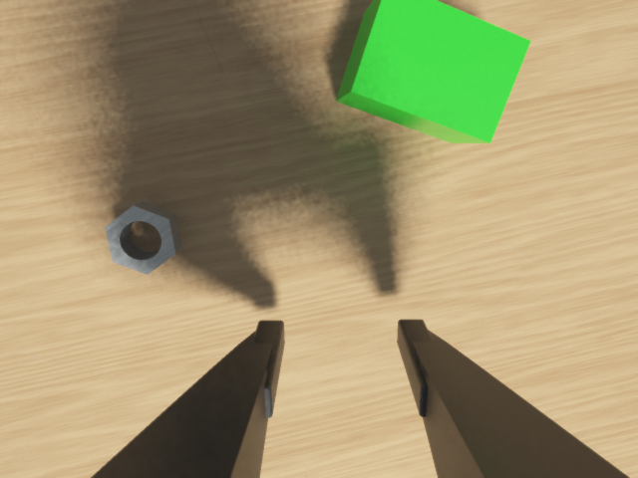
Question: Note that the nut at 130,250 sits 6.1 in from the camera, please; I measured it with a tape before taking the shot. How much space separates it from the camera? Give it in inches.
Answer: The camera is 6.1 in from the nut at 130,250.

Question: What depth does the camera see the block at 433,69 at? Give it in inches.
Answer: Depth: 5.1 in.

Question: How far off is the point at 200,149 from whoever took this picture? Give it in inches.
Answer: That's 6.2 in.

